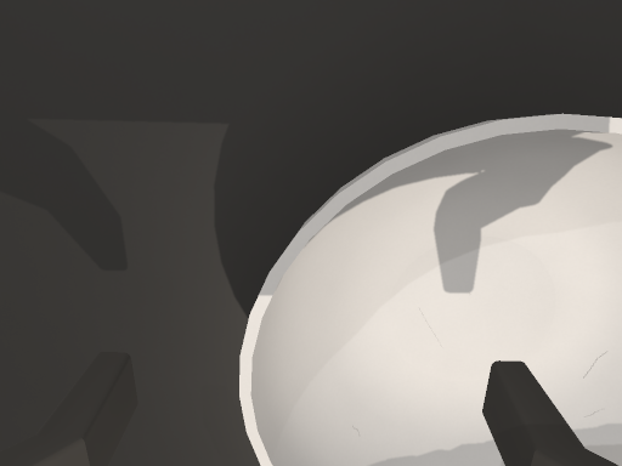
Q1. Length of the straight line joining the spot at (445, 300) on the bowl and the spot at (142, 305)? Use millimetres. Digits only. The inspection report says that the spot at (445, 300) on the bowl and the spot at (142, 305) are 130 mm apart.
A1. 130

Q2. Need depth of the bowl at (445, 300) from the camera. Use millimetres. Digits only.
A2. 205

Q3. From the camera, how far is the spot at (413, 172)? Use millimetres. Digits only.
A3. 163

